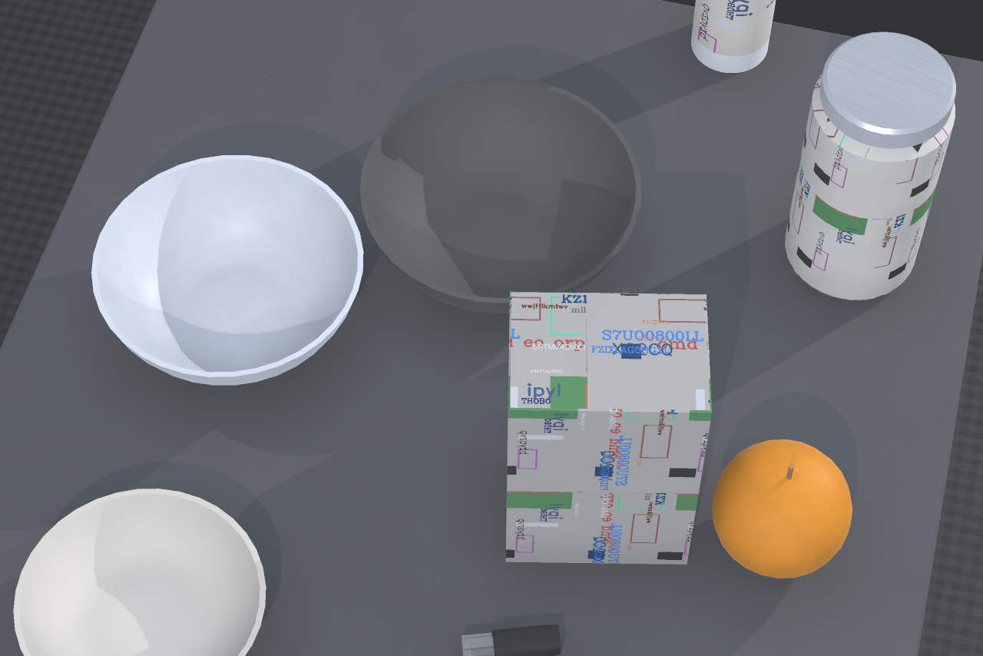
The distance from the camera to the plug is 107.7 cm.
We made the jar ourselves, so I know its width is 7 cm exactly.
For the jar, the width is 7 cm.
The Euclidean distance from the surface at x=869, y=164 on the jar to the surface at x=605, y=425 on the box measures 20.9 cm.
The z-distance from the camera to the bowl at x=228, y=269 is 121 cm.
